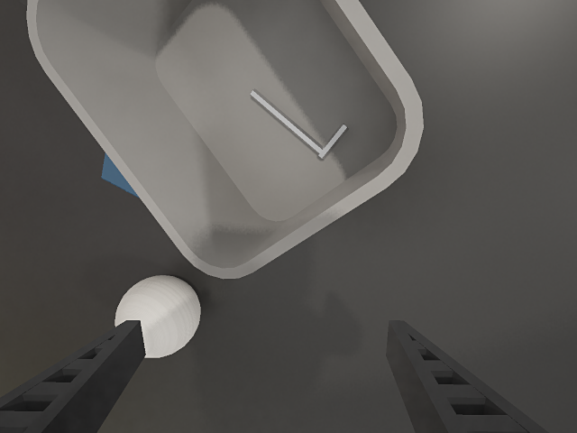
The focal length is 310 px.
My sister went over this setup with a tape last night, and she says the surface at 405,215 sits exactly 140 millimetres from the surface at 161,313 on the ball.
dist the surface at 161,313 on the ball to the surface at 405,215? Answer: 140 millimetres.
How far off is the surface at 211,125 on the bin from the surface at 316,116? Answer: 59 millimetres.
